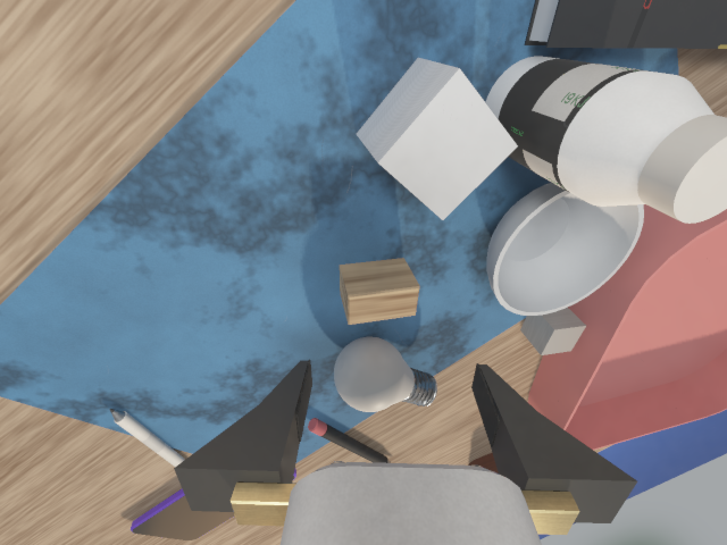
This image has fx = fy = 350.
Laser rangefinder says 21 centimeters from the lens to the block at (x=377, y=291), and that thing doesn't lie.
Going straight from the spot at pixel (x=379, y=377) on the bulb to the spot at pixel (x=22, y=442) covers 28 centimeters.
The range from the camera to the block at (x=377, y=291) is 21 centimeters.
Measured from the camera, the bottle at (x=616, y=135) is 12 centimeters away.
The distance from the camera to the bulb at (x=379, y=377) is 24 centimeters.
